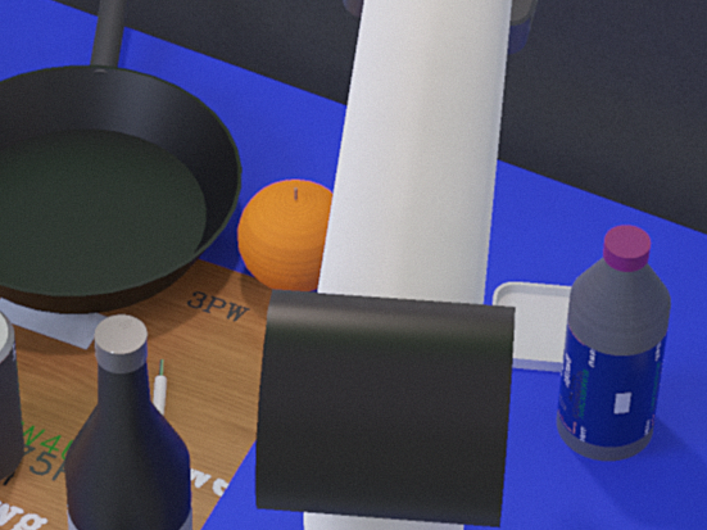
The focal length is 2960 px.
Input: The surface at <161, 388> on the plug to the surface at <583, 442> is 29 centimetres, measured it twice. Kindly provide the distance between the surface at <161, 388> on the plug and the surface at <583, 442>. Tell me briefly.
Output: It's 29 centimetres, as stated.
